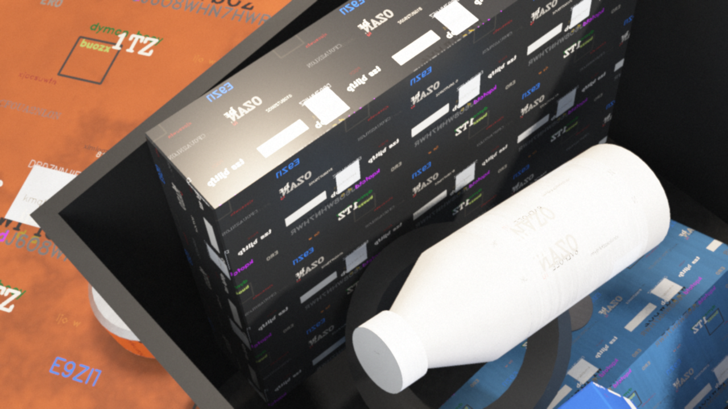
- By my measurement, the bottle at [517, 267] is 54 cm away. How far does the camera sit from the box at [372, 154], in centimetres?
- 57.9 cm
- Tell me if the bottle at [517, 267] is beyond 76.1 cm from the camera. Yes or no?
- No
